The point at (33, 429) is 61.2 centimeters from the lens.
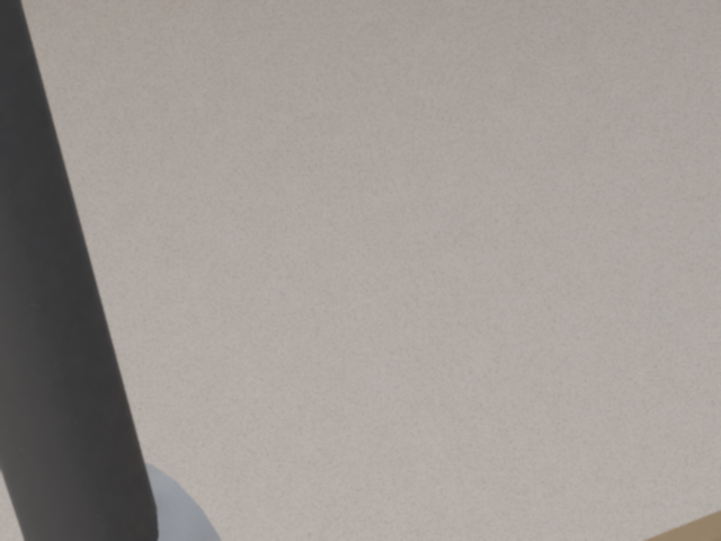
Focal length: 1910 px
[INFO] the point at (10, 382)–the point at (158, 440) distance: 167.2 centimeters.
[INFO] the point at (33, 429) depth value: 61.2 centimeters.
